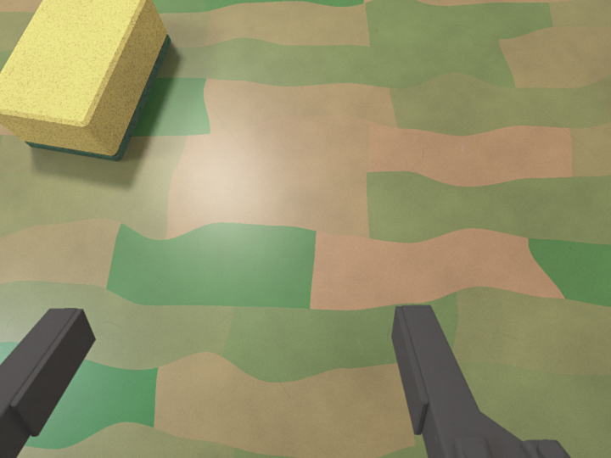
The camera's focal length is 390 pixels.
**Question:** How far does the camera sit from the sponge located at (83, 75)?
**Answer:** 21.6 cm

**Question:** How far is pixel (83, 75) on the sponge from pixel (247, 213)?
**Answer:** 11.6 cm

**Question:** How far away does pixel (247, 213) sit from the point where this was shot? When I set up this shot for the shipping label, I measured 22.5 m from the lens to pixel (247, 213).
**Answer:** It looks closer to 22.5 cm, so I'd double-check that 22.5 m.

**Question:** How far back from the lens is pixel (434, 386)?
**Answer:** 9.5 cm

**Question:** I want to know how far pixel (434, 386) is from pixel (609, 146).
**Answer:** 21.3 cm

